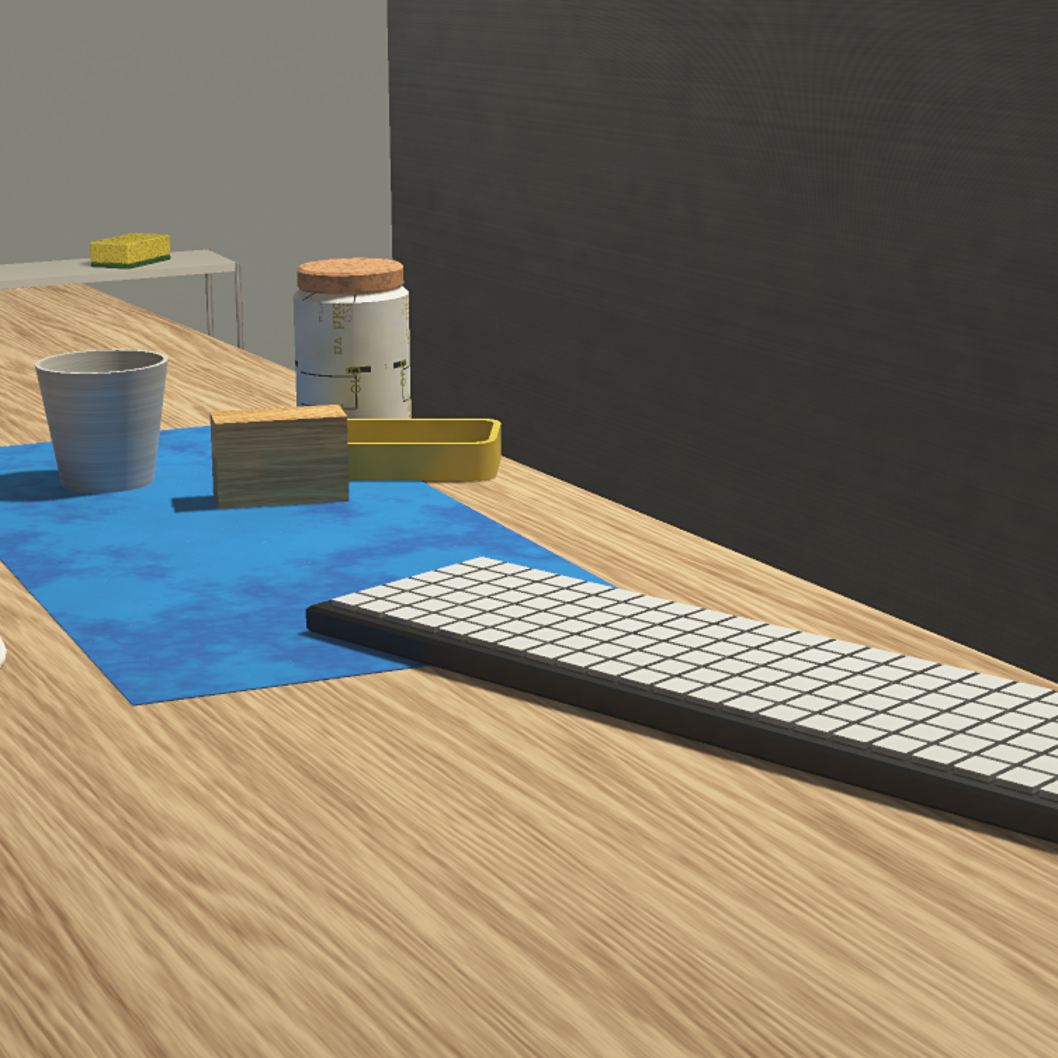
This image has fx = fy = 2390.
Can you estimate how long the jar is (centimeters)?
10.8 cm

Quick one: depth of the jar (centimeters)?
161.7 cm

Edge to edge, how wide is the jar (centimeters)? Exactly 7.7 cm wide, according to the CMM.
7.7 cm

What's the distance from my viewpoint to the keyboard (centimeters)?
104.8 cm

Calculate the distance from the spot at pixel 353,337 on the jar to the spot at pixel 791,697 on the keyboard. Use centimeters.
63.3 cm

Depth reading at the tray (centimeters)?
154.5 cm

